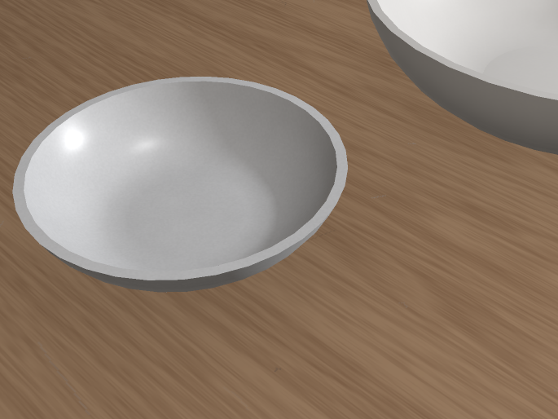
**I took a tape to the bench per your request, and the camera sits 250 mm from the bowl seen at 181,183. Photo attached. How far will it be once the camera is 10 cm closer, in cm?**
15 cm

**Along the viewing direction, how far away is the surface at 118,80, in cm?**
30.7 cm

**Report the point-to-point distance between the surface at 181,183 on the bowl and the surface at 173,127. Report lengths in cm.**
2.2 cm

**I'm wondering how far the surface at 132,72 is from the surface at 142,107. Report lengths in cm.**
5.8 cm

